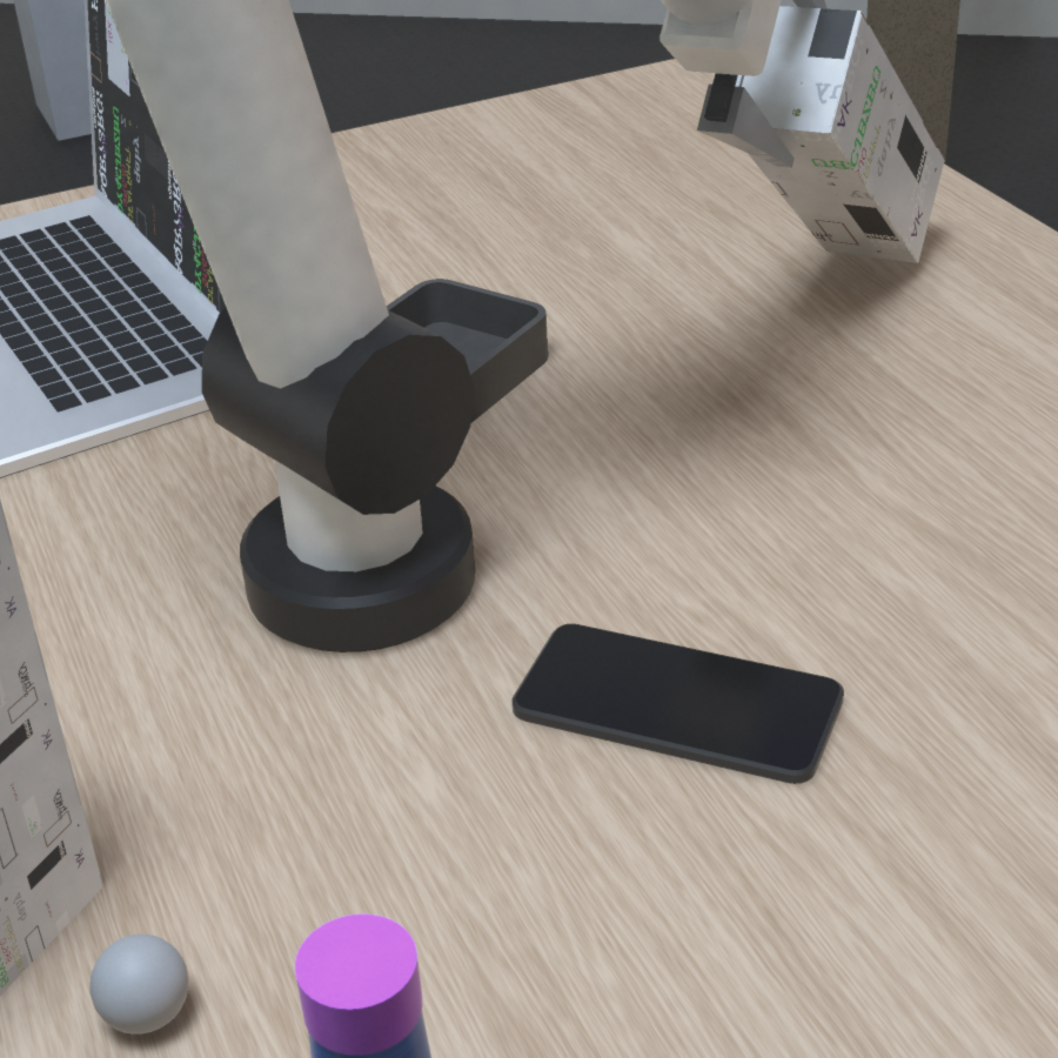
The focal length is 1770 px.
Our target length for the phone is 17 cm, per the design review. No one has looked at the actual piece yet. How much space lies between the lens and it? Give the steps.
Physical span: about 14.9 cm
Edge pixels: (532, 665), (829, 735)
Apparent span = sqrt((829 - 532)^2 + (735 - 665)^2) = 305 px
Distance from the camera = focal length * physical span / apparent span = 1770 * 14.9 / 305 = 86.5 cm
